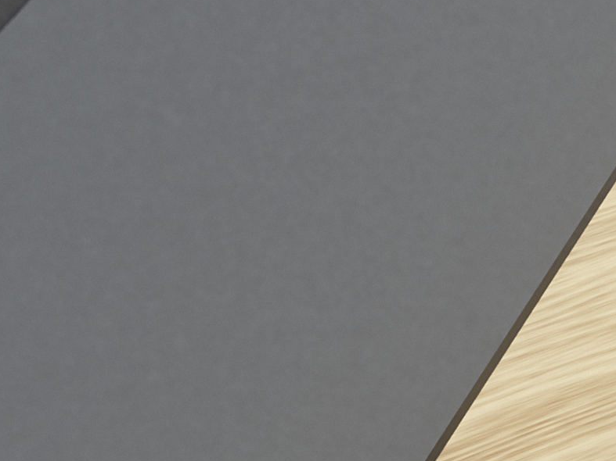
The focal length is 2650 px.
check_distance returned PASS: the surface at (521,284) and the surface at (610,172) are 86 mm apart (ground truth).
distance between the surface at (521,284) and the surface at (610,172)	86 mm
